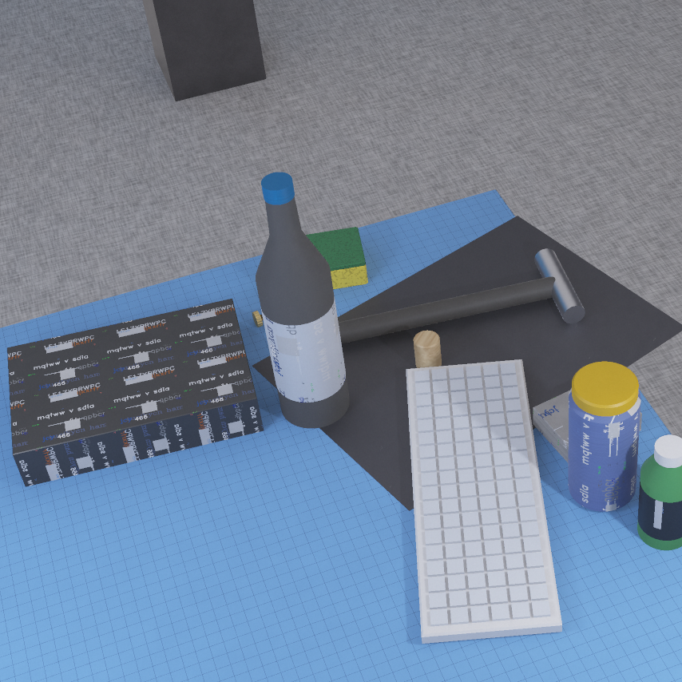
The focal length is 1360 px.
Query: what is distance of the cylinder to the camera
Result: 1.5 meters
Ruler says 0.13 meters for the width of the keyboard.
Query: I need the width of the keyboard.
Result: 0.13 meters
